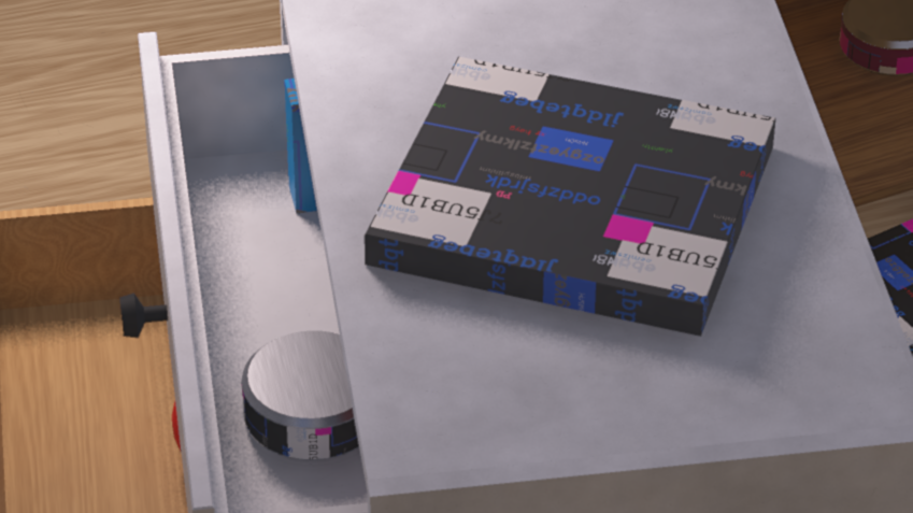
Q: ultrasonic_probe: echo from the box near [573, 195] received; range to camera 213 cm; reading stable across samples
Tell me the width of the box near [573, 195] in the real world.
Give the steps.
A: Distance = 213.0 cm, as given
Edges: (405, 156), (741, 227)
Size in the image = sqrt((741 - 405)**2 + (227 - 156)**2) = 343 px
Focal length ~ 3020 px
Physical size = distance * size in the image / focal length = 213.0 * 343 / 3020 = 24.2 cm
